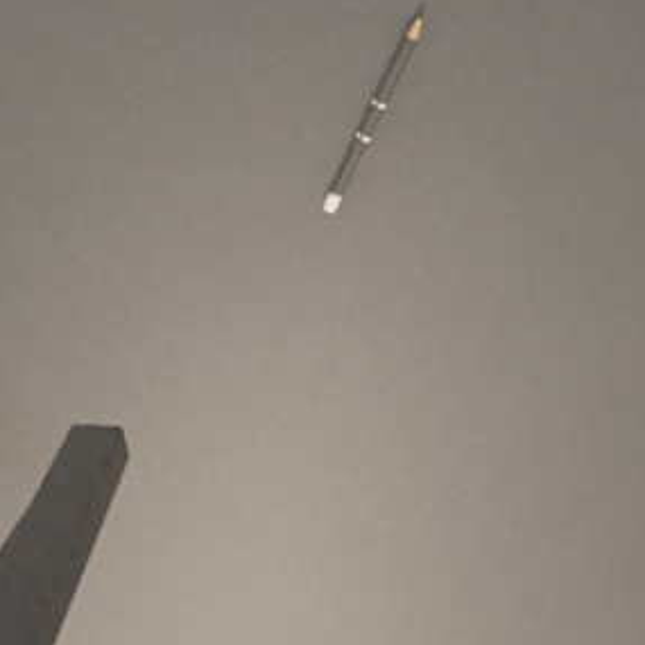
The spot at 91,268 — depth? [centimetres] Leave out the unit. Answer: 40.6
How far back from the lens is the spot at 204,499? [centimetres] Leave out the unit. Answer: 51.8
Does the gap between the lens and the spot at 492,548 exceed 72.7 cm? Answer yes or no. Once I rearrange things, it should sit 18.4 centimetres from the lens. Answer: no
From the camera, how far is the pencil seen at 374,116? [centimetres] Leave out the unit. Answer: 33
